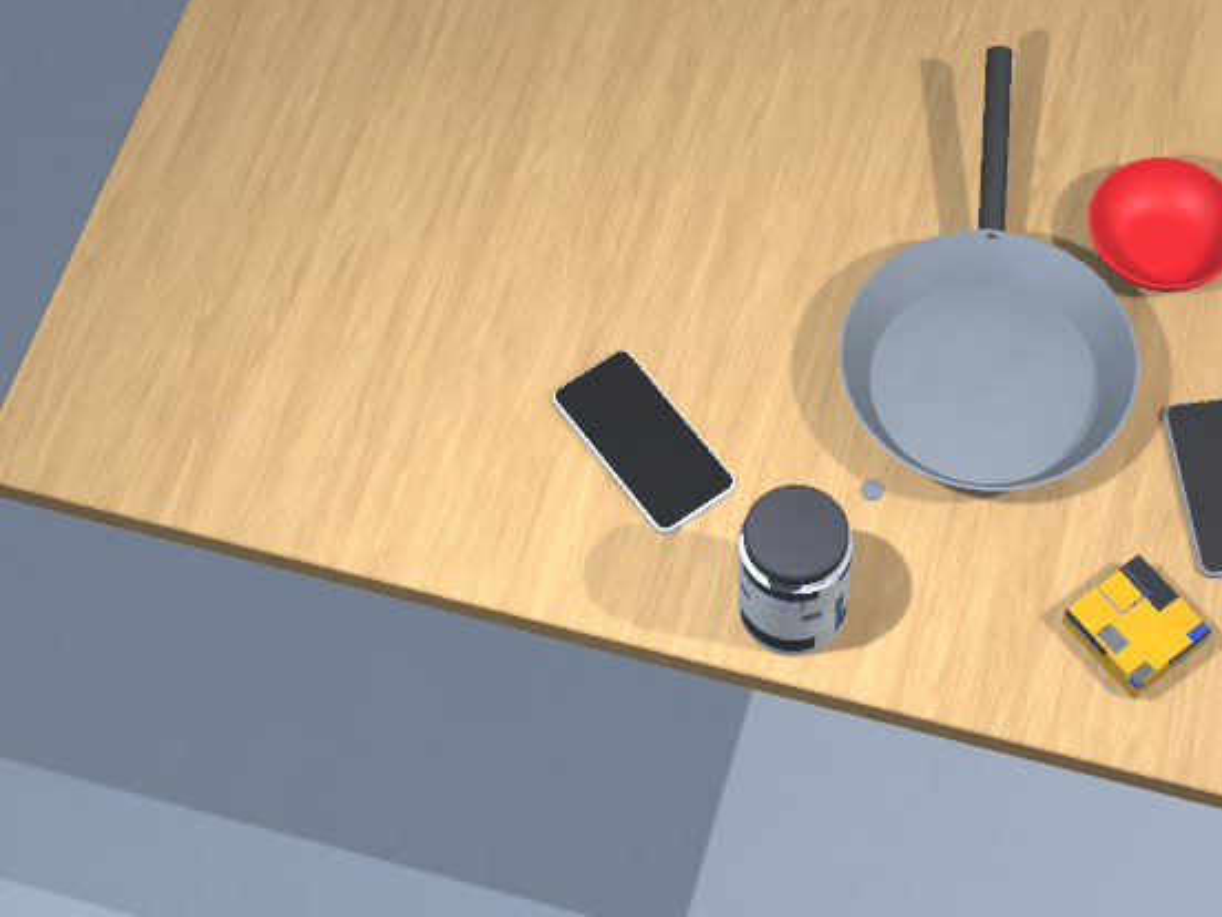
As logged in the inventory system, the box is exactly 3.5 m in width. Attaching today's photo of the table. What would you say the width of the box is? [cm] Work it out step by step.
3.5 m can't be right, so I'll go by the picture.
Depth ≈ 207.1 cm
Edge pixels: (1098, 661), (1173, 591)
Span in pixels = √((1173 - 1098)² + (661 - 591)²) = 103 px
Focal length ≈ 2710 px
Actual span = depth · span in pixels / focal length = 207.1 · 103 / 2710 = 7.9 cm
